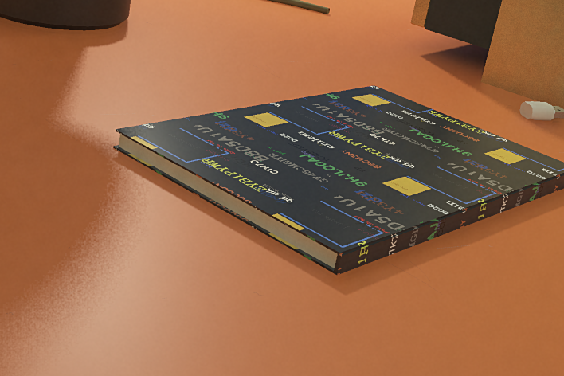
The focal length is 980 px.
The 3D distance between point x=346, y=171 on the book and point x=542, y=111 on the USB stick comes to 22.6 cm.
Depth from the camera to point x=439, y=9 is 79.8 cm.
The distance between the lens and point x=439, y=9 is 79.8 cm.
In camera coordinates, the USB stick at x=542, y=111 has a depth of 68 cm.
